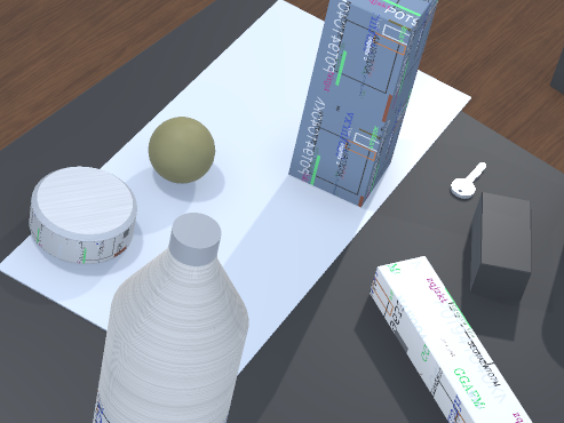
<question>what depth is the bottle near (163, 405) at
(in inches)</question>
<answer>Approx. 46.3 inches.</answer>
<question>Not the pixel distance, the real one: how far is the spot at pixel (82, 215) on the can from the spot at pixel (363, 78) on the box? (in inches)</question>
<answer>Approx. 10 inches.</answer>
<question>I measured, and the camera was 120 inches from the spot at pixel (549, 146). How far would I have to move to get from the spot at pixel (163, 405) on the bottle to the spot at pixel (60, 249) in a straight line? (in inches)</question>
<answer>Approx. 14.1 inches.</answer>
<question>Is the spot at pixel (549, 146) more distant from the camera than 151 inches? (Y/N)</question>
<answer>N.</answer>
